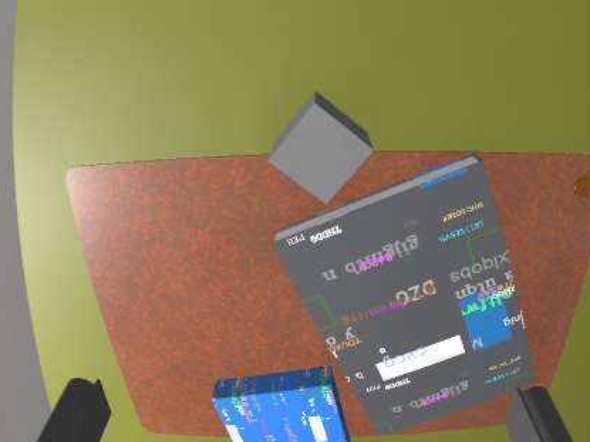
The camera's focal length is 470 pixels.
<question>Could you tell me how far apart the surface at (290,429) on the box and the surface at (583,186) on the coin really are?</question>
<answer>about 13.6 inches</answer>
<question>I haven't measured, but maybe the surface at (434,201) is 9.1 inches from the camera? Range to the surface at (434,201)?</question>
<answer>about 13 inches</answer>
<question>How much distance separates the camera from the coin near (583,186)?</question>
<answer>about 13.2 inches</answer>
